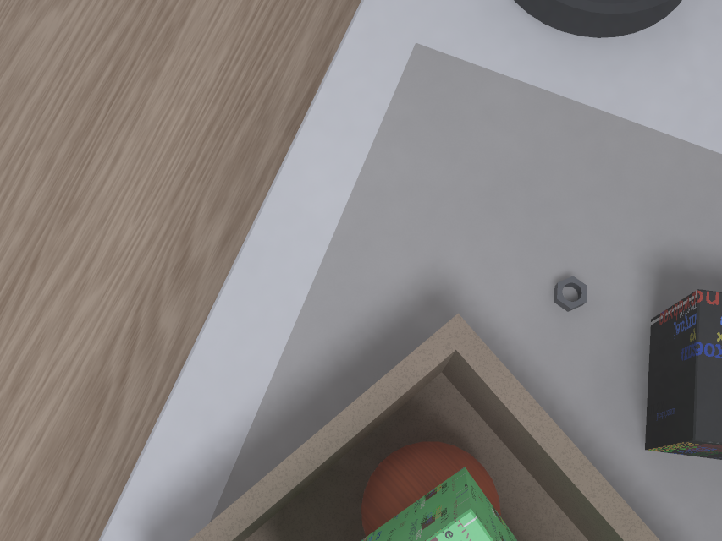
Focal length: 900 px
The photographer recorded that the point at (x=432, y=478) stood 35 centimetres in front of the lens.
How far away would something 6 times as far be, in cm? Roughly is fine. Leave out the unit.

210

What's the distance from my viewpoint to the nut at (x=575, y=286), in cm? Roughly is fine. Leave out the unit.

42

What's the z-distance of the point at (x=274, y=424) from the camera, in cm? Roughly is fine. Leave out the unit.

41

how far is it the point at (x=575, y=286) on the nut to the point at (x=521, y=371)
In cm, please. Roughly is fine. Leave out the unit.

5

